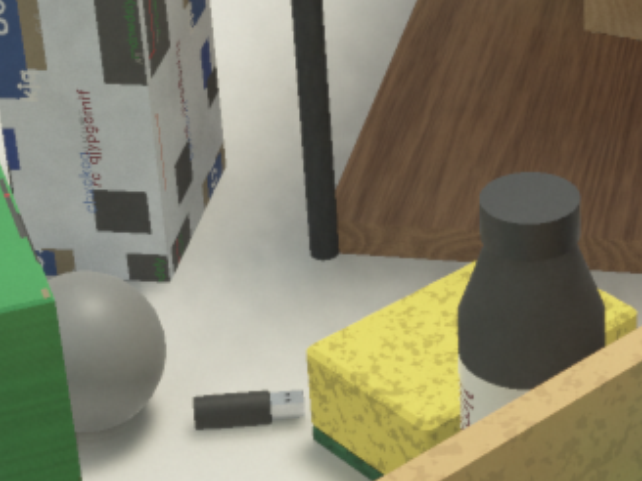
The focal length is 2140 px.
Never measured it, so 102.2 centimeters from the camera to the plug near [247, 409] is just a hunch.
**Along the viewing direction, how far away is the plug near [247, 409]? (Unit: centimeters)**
75.9 centimeters

